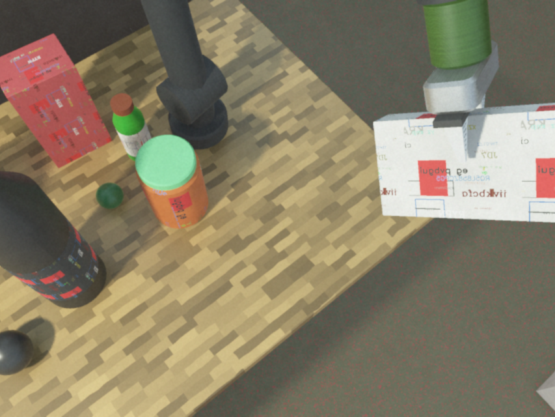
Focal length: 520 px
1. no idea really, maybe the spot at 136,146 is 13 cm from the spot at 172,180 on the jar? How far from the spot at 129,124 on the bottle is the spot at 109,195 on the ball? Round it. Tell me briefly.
Roughly 11 cm in a straight line.
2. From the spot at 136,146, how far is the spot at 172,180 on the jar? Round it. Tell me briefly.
Estimated: 16 cm.
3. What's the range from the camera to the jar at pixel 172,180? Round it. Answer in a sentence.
Its depth is about 66 cm.
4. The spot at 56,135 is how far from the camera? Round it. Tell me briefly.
Roughly 76 cm from the viewpoint.
